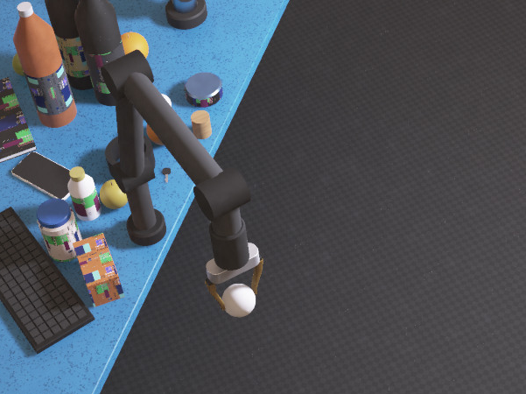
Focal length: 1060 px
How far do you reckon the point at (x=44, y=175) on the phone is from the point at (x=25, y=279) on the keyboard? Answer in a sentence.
The point at (x=44, y=175) on the phone and the point at (x=25, y=279) on the keyboard are 0.28 meters apart.

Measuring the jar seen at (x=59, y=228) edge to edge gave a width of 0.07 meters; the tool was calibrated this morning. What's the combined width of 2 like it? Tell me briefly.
It works out to 0.14 meters.

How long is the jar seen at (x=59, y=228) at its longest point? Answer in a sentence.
The longest visible dimension of the jar seen at (x=59, y=228) is 0.13 meters.

